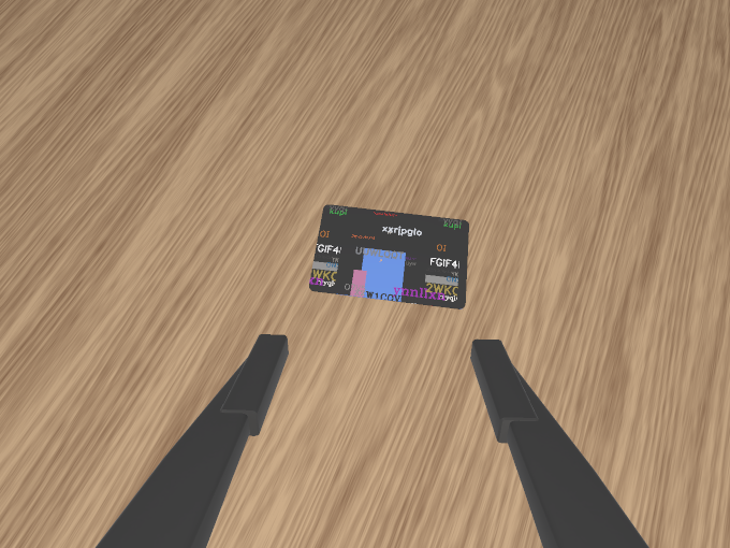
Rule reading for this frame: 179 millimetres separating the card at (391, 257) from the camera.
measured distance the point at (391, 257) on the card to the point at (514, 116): 101 millimetres
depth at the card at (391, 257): 179 millimetres
